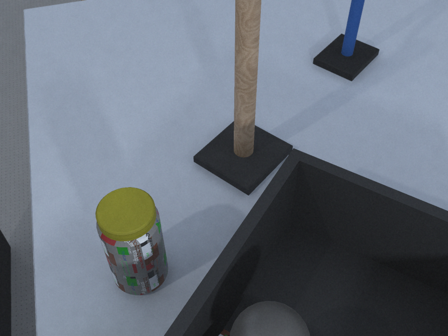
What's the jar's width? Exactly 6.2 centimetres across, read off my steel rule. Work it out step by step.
Actual span ≈ 6.2 cm (given)
Answer: 6.2 cm
